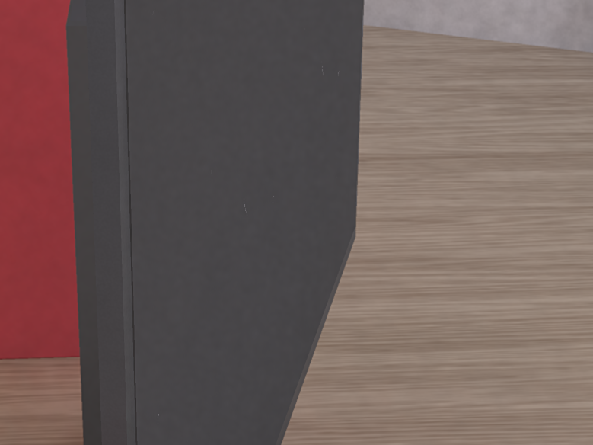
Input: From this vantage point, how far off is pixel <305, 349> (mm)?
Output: Roughly 808 millimeters from the viewpoint.
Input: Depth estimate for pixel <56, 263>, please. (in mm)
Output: It's about 2351 millimeters away.
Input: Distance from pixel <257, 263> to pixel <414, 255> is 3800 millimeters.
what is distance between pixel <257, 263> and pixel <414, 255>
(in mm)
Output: It comes to 3800 millimeters.
